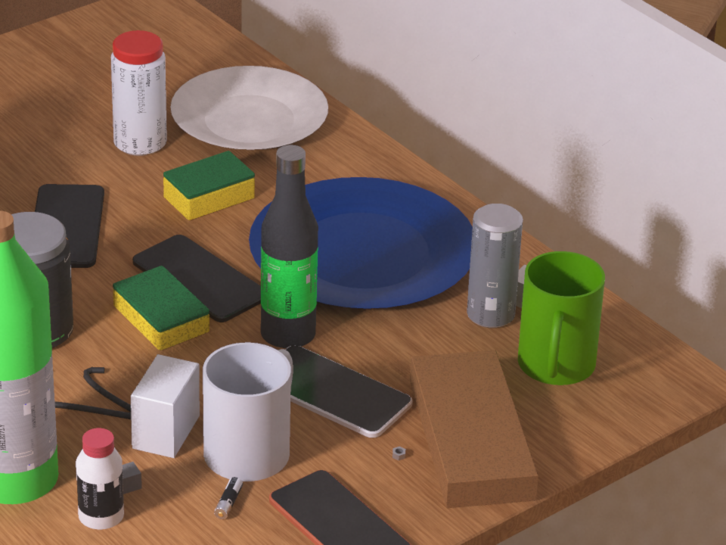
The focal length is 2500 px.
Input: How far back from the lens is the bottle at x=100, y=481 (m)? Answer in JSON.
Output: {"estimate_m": 2.41}
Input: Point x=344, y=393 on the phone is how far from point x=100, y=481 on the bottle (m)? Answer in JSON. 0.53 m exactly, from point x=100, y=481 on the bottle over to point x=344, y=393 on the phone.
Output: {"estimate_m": 0.53}
